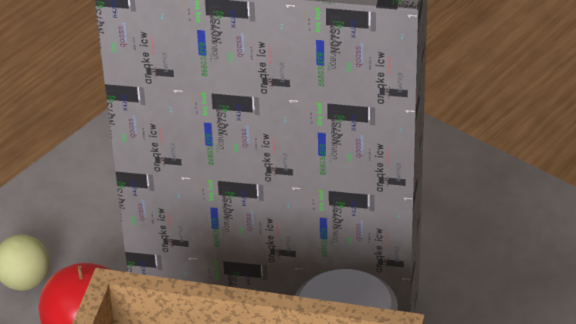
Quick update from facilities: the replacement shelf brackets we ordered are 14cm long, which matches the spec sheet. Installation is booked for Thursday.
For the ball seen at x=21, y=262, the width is 4cm.
